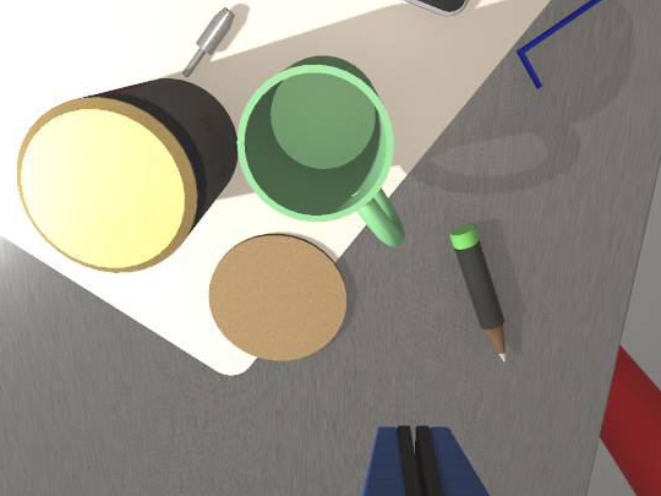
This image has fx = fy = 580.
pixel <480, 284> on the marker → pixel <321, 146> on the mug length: 12.6 centimetres.
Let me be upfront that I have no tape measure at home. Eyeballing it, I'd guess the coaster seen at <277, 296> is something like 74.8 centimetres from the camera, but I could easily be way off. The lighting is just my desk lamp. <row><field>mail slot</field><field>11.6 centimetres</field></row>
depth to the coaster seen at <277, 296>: 36.9 centimetres.
